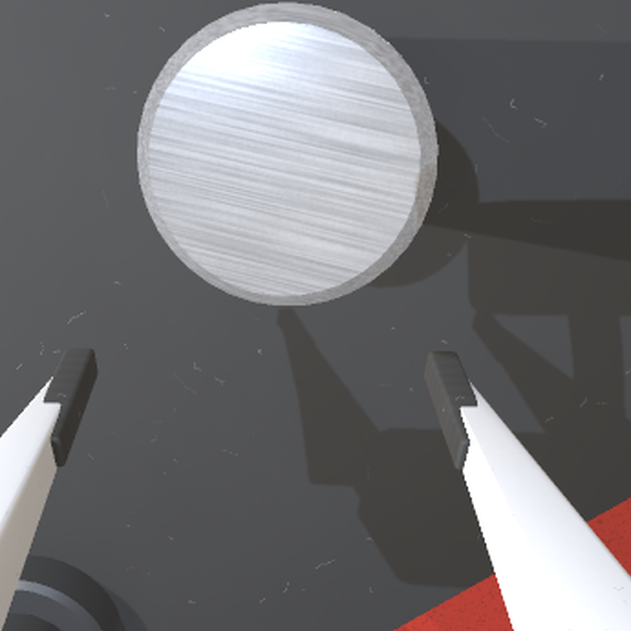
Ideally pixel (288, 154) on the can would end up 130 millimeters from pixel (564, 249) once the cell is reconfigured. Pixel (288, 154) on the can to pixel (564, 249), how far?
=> About 167 millimeters apart.
